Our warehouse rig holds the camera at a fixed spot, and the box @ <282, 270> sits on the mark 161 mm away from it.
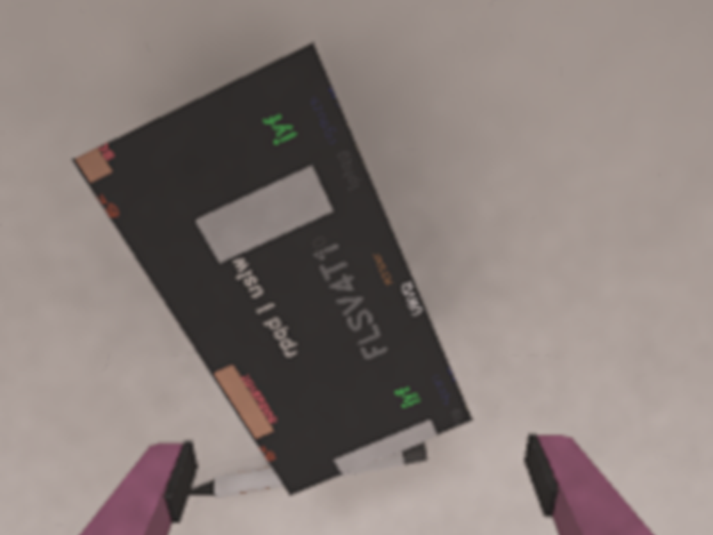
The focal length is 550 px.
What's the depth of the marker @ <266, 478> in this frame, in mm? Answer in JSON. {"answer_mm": 259}
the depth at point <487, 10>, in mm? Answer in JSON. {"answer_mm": 208}
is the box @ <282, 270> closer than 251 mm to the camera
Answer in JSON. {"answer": true}
